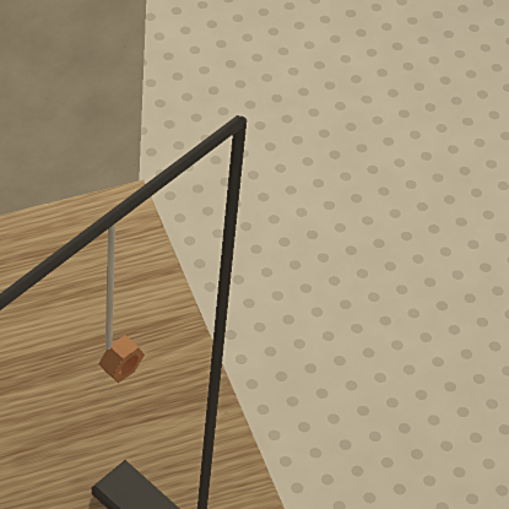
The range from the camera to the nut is 40.2 in.
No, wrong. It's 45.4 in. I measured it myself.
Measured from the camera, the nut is 45.4 in away.
